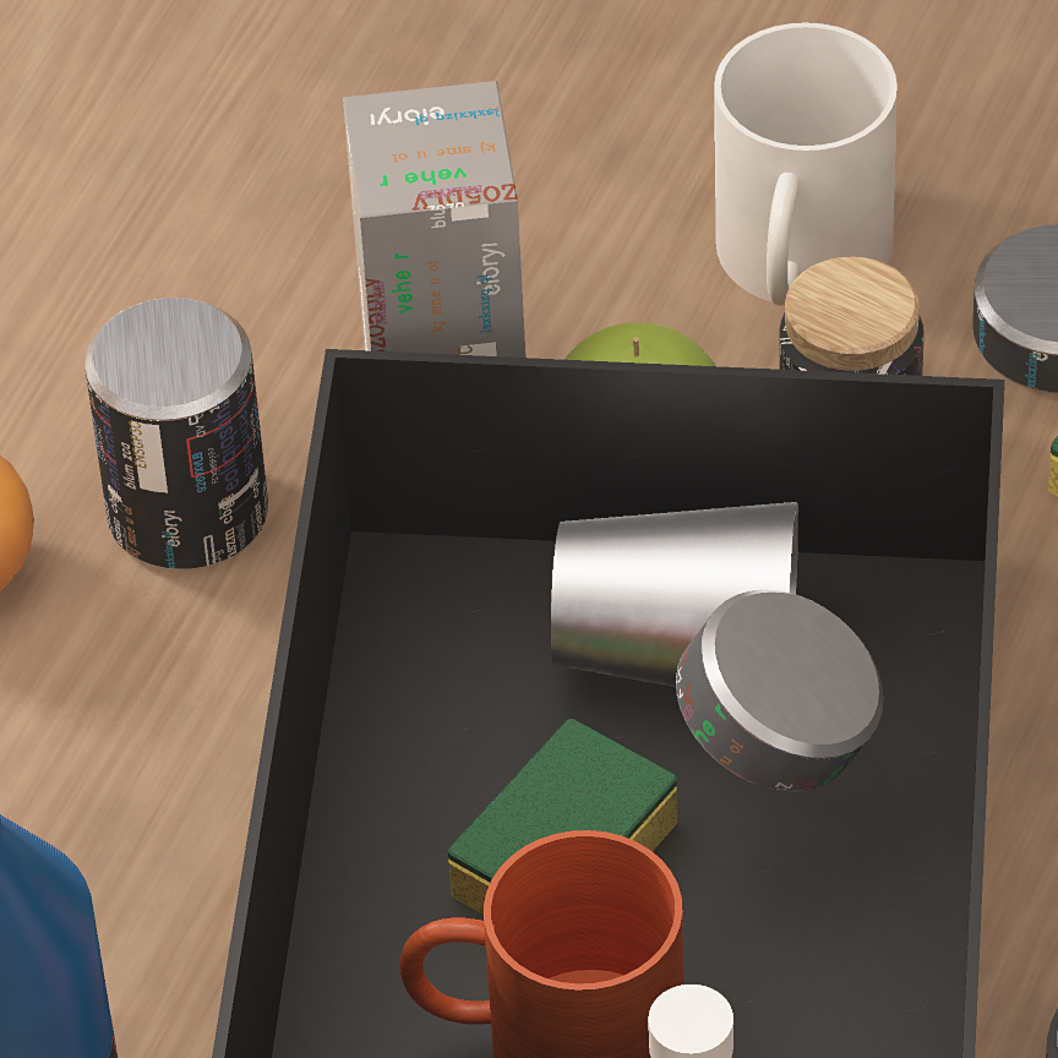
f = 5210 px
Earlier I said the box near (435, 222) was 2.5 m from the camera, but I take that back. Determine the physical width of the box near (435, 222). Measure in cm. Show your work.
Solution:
Distance ≈ 227.0 cm
Opposite edges: (354, 232), (519, 218)
Apparent size = √((519 - 354)² + (232 - 218)²) = 166 px
Physical size = distance · apparent size / focal length = 227.0 · 166 / 5210 = 7.2 cm
